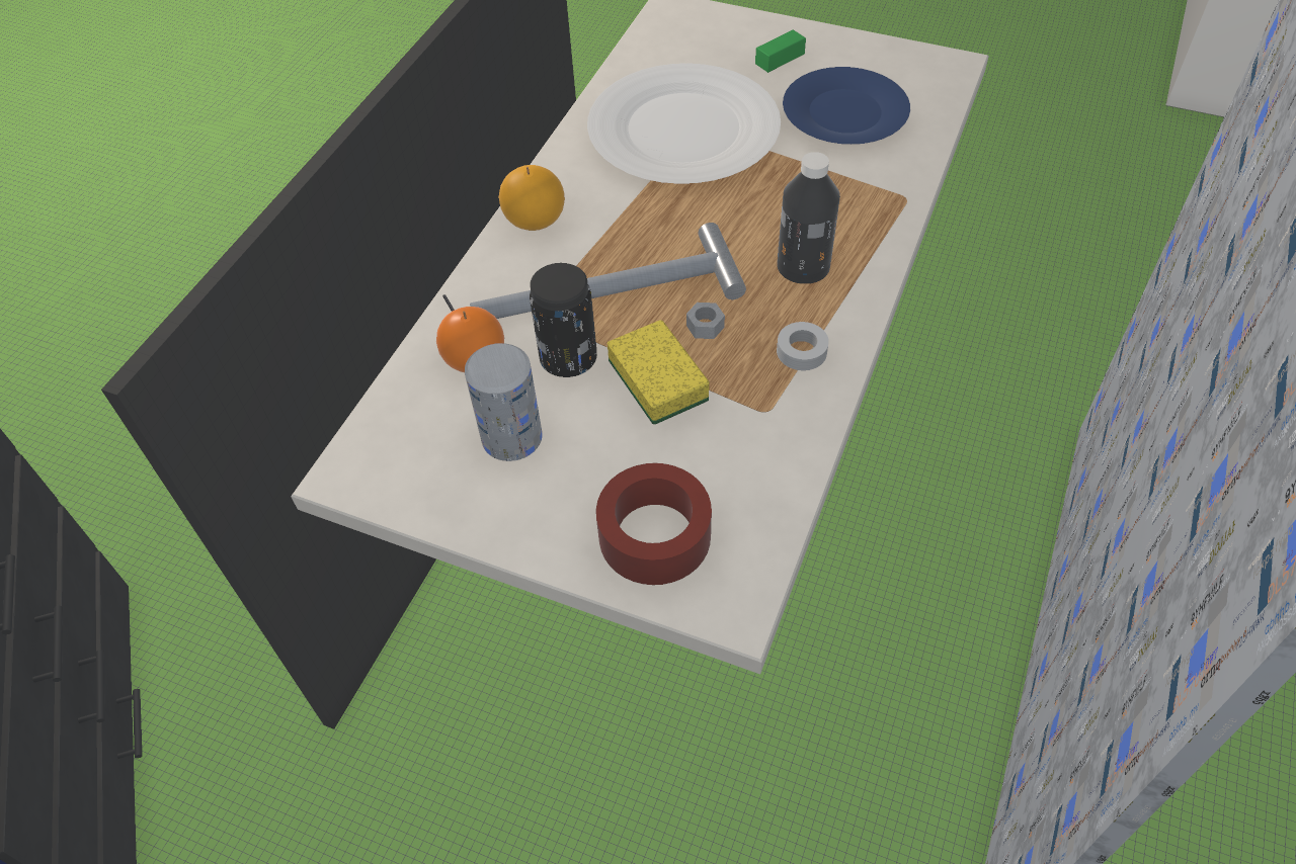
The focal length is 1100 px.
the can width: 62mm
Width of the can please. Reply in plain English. That's given as 62mm.
